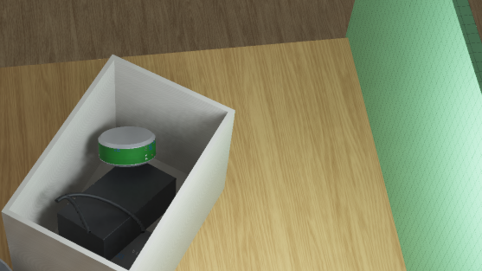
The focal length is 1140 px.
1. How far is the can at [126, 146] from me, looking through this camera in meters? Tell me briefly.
The depth is 1.64 meters.
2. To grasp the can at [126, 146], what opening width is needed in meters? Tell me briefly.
I'd say 0.08 meters.
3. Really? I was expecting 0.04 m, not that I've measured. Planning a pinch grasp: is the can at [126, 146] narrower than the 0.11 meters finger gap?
Yes.
